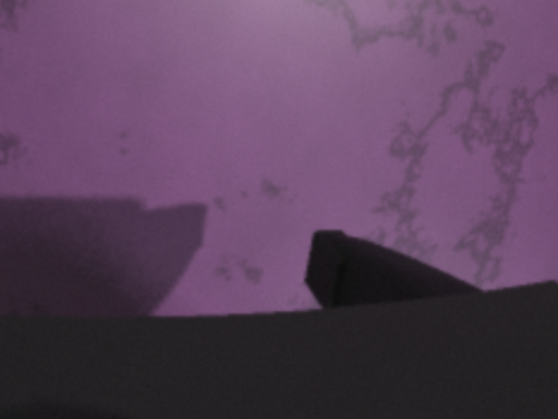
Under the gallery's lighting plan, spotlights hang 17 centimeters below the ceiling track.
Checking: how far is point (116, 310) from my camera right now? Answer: The range from the camera to point (116, 310) is 20.2 centimeters.
